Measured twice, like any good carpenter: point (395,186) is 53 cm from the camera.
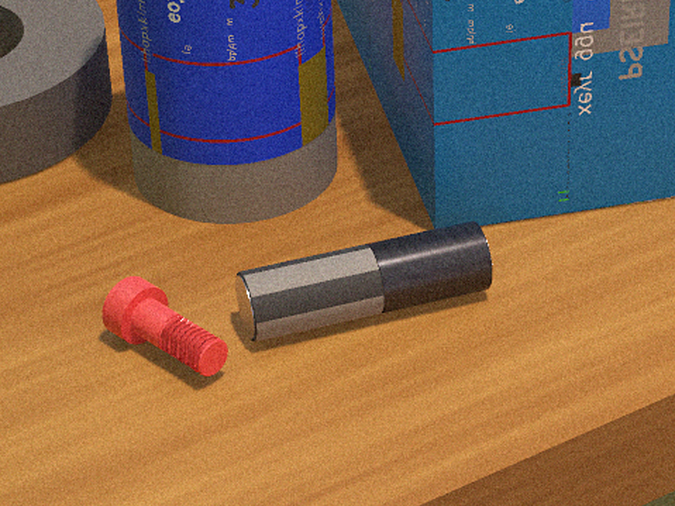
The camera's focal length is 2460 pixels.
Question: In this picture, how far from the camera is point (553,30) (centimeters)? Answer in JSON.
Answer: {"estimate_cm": 49.2}

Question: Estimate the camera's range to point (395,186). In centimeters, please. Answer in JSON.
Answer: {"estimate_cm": 53}

